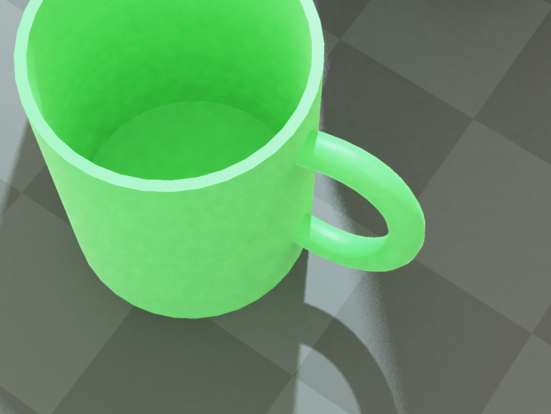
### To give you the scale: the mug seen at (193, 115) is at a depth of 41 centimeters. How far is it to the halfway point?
That comes to 20.5 centimeters.

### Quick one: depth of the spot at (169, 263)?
The depth is 34.1 centimeters.

